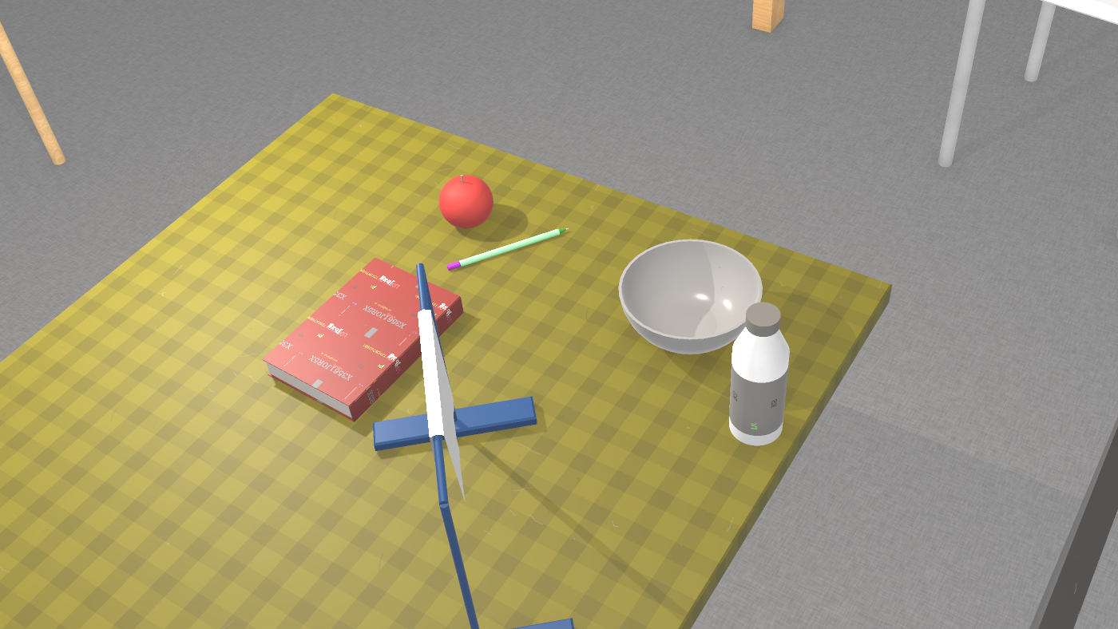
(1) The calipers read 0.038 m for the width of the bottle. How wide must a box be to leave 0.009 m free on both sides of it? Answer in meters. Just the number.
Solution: 0.056
